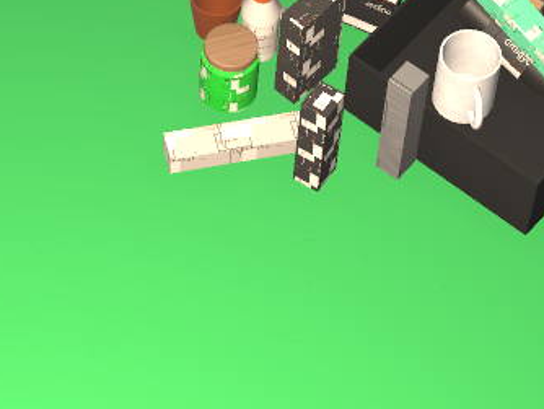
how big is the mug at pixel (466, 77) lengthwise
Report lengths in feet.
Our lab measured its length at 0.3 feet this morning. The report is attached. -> Along its longest axis, the mug at pixel (466, 77) measures 0.3 feet.
